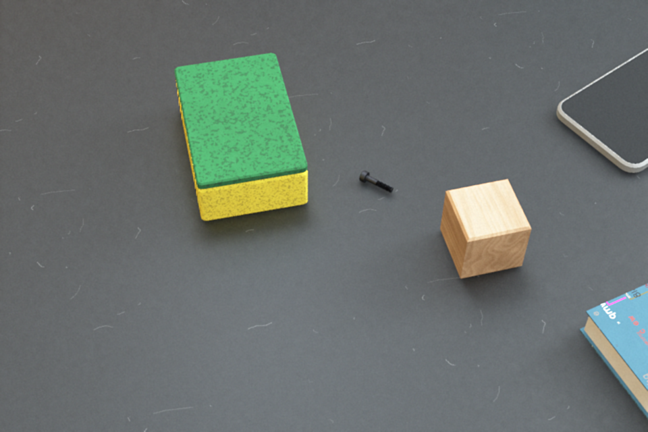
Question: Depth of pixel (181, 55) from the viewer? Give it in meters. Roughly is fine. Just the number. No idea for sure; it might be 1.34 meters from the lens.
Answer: 0.76

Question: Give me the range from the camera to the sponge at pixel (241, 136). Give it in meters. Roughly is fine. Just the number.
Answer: 0.66

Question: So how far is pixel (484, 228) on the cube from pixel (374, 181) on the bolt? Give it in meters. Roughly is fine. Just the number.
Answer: 0.1

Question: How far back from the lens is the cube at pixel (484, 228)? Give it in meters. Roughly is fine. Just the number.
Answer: 0.61

